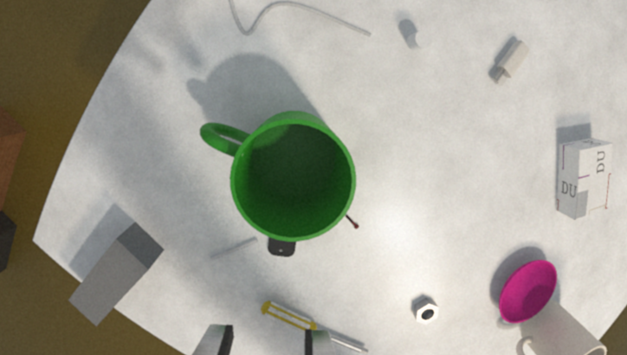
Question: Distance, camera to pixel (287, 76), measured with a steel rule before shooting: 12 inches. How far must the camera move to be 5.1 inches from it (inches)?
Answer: 6.9

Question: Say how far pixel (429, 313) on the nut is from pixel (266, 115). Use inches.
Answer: 11.4

